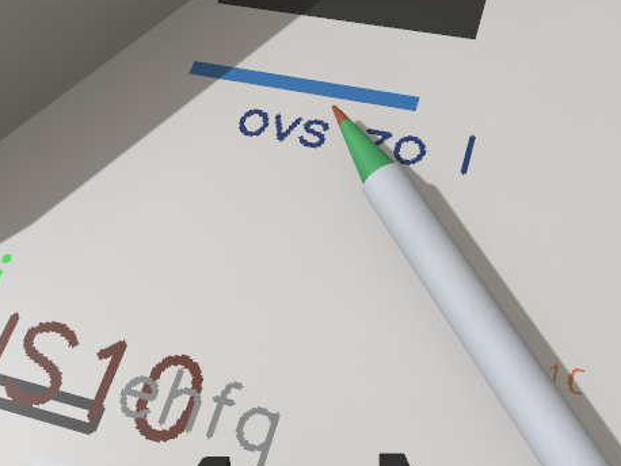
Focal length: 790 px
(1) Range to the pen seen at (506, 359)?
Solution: 125 mm
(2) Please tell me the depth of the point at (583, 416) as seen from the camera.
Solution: 128 mm
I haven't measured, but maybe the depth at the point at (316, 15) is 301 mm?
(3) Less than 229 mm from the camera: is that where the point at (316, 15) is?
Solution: yes
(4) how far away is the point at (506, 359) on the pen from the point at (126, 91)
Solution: 101 mm
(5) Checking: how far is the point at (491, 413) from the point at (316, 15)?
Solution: 96 mm
